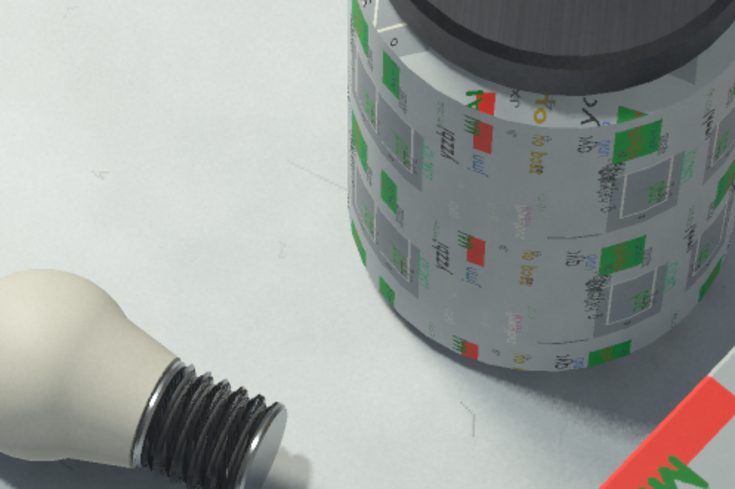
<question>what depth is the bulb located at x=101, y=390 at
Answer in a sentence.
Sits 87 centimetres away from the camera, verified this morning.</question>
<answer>The bulb located at x=101, y=390 has a depth from the camera of 87 centimetres.</answer>
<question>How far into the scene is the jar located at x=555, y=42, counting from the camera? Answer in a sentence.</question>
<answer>The camera sees the jar located at x=555, y=42 at a depth of 79 centimetres.</answer>
